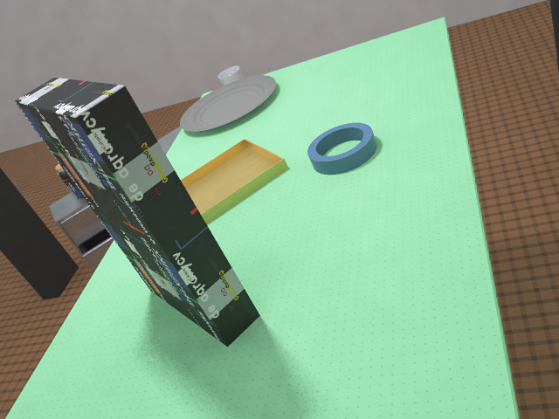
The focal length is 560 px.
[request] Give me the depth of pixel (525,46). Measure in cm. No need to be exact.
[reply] 274 centimeters
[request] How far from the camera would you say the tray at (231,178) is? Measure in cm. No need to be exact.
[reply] 93 centimeters
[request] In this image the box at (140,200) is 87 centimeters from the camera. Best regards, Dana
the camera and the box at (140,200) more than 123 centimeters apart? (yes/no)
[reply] No
